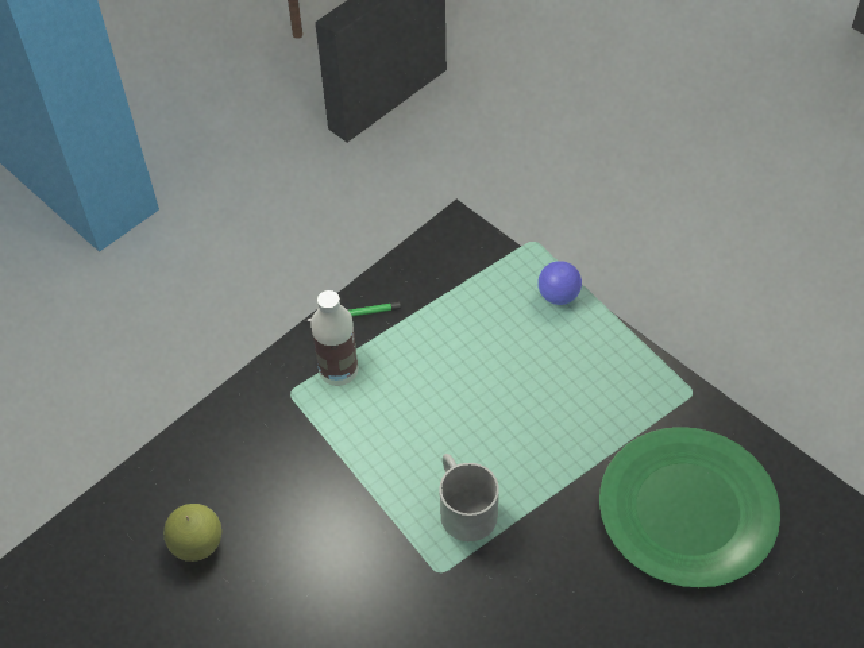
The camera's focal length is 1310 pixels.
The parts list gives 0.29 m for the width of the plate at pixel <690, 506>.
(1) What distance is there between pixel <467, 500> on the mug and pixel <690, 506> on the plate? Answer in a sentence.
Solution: As the crow flies, pixel <467, 500> on the mug to pixel <690, 506> on the plate is 0.36 m.
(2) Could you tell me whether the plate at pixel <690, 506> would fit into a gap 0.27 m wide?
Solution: No
